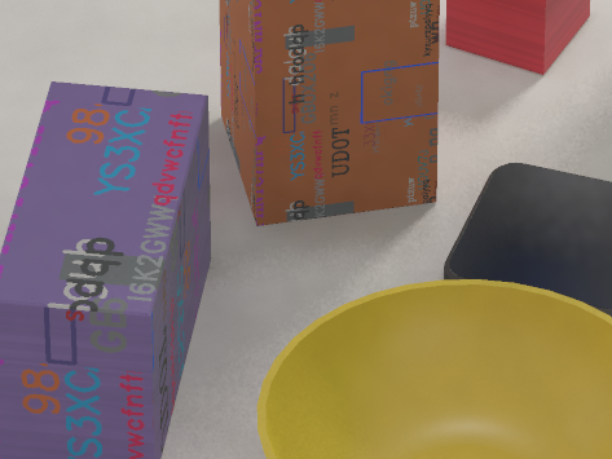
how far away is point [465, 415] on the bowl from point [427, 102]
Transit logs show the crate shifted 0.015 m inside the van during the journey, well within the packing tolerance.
0.14 m
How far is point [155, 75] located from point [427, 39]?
0.15 m
